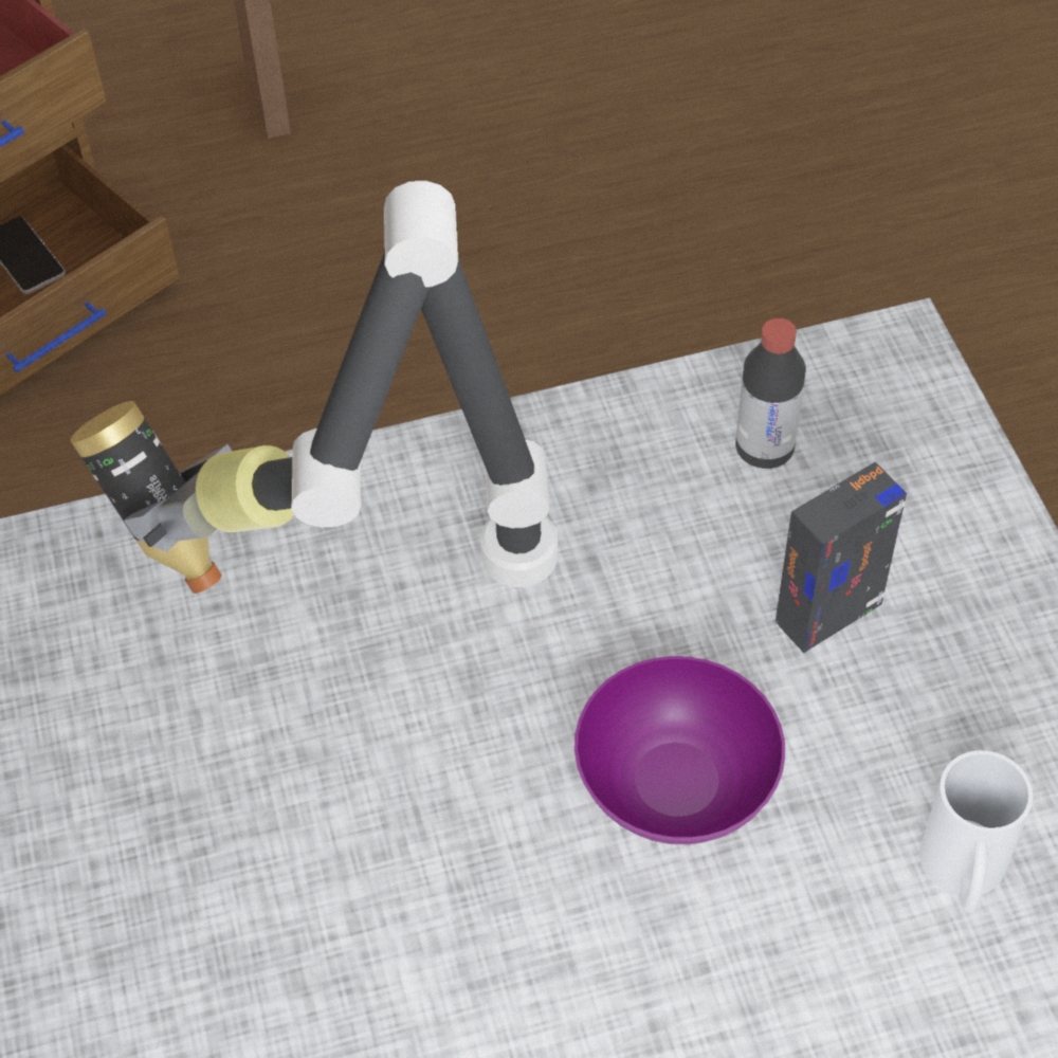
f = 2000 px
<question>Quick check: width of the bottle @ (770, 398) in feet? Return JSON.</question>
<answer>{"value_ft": 0.2}</answer>
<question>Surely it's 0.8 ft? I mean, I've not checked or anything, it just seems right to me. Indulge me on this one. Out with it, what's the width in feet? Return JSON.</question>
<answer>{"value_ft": 0.2}</answer>
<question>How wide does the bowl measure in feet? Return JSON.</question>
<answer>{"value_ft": 0.5}</answer>
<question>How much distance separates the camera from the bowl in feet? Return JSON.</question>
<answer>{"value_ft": 5.5}</answer>
